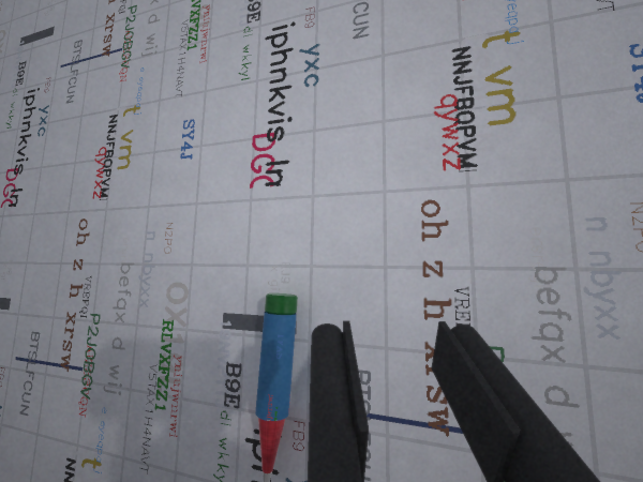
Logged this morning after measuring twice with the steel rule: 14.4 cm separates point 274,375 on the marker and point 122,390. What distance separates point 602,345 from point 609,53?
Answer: about 15.8 cm
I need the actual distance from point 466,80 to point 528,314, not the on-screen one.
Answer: about 14.3 cm
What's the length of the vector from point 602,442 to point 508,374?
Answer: about 12.7 cm
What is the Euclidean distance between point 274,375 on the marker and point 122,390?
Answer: 14.4 cm
